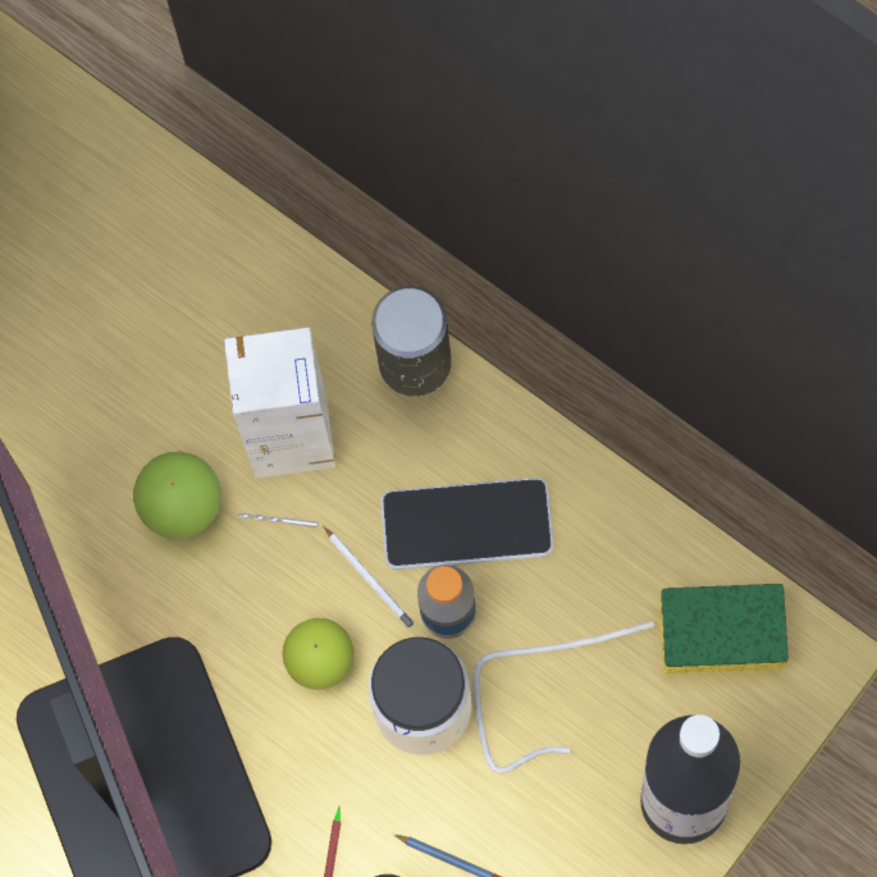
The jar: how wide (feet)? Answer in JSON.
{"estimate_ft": 0.3}
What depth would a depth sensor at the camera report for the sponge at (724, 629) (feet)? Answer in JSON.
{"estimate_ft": 8.7}
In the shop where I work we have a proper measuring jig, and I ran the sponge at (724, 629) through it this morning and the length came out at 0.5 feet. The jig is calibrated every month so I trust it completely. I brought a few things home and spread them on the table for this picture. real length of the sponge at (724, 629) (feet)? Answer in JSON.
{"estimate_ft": 0.5}
